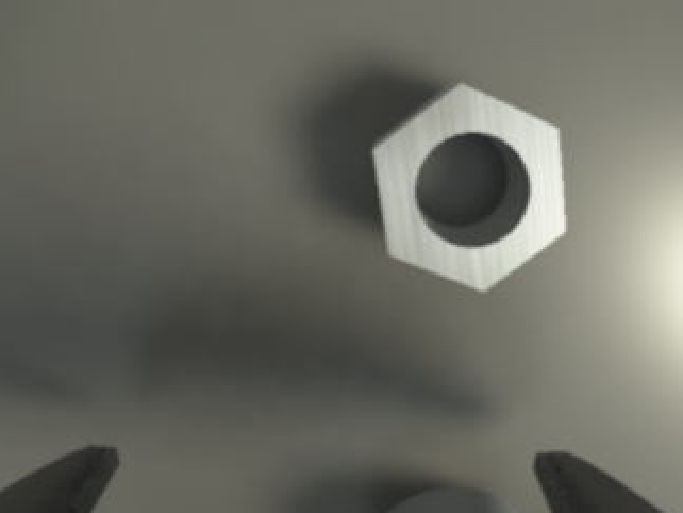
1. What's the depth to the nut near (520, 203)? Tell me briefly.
Roughly 3.8 inches from the viewpoint.
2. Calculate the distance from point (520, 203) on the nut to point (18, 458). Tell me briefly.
5.9 inches or so.
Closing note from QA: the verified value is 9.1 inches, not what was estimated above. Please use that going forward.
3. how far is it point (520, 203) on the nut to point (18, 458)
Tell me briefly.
Straight line: 9.1 inches.
